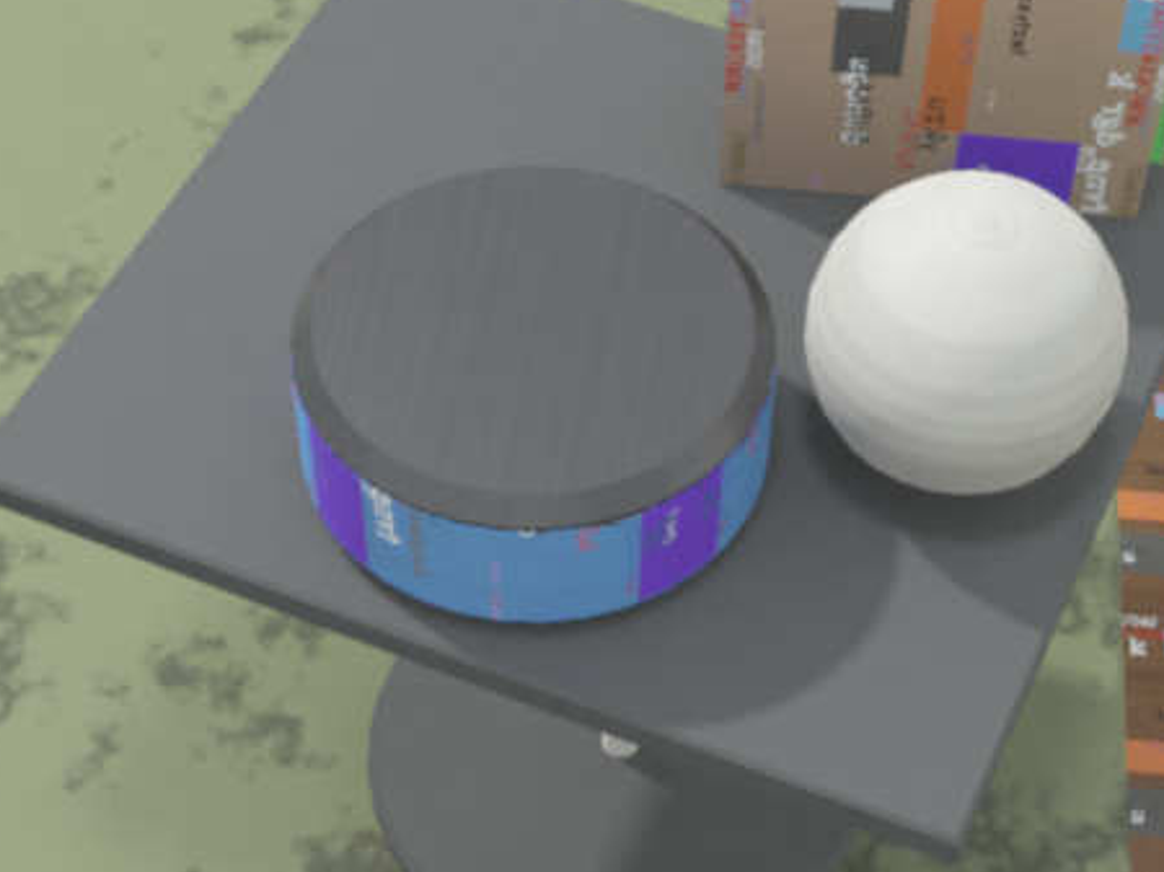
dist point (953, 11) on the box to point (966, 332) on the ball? 8 cm.
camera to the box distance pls 49.3 cm.
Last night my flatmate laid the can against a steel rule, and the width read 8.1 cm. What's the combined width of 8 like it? 64.8 cm.
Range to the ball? 44.3 cm.
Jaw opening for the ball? 5.5 cm.
